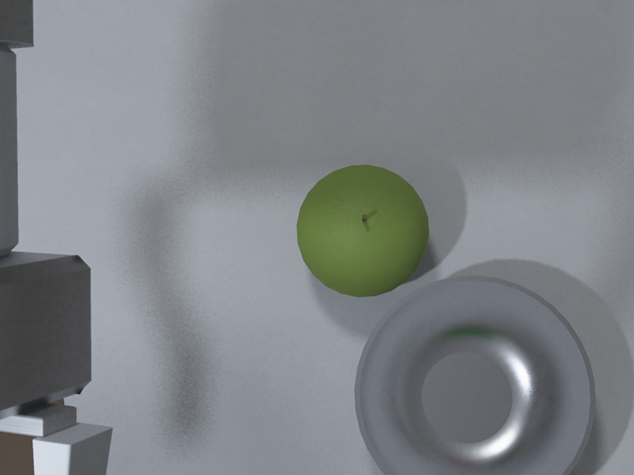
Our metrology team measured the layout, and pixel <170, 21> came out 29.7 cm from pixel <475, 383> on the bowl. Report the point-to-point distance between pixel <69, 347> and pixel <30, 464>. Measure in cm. 37.3 cm.
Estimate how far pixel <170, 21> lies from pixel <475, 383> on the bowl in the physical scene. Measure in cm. 29.7 cm.
